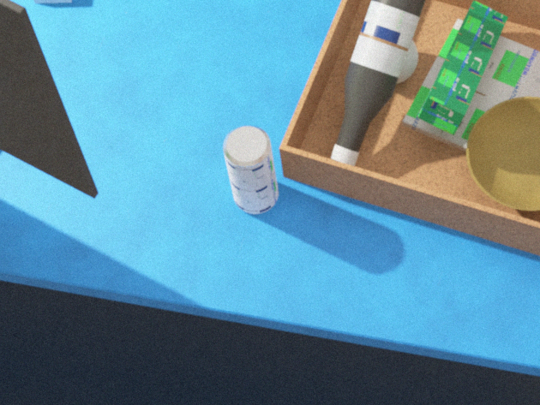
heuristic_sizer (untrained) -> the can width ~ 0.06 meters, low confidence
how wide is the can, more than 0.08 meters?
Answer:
No.
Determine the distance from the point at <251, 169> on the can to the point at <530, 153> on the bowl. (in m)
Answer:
0.34
